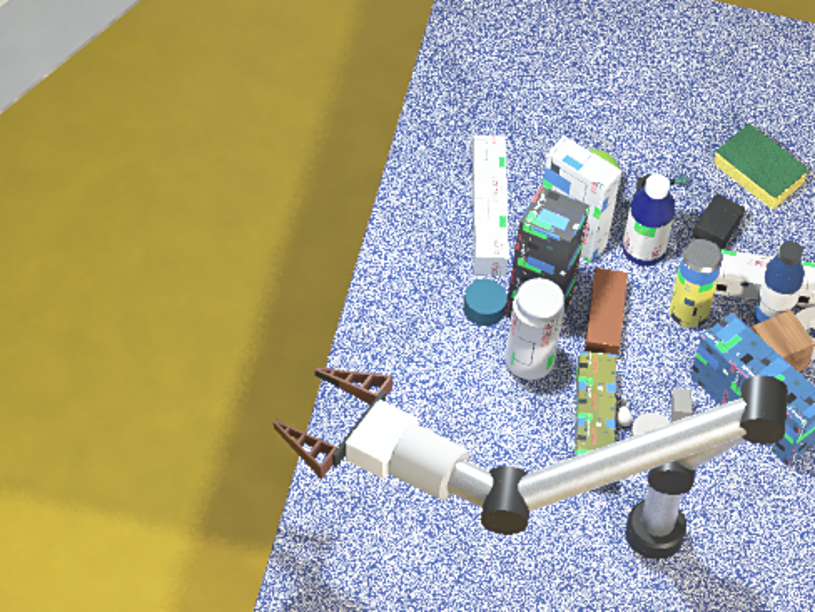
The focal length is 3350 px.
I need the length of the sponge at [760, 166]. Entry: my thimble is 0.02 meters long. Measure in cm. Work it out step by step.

Distance ≈ 452.9 cm
Edges: (728, 140), (792, 191)
Size in the image = sqrt((792 - 728)^2 + (191 - 140)^2) = 82 px
Real size = distance * size in the image / focal length = 452.9 * 82 / 3350 = 11.1 cm
